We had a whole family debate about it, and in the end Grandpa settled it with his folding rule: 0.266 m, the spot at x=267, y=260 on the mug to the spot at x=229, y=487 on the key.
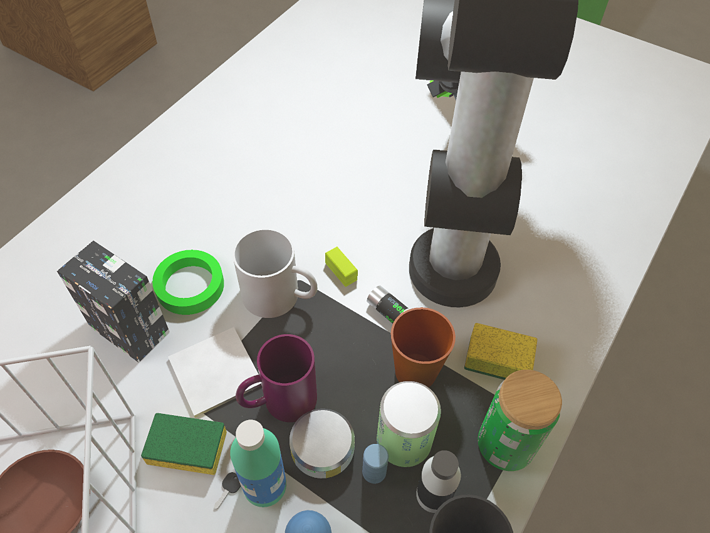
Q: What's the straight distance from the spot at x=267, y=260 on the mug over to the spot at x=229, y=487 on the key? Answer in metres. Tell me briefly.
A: I get 0.266 meters.
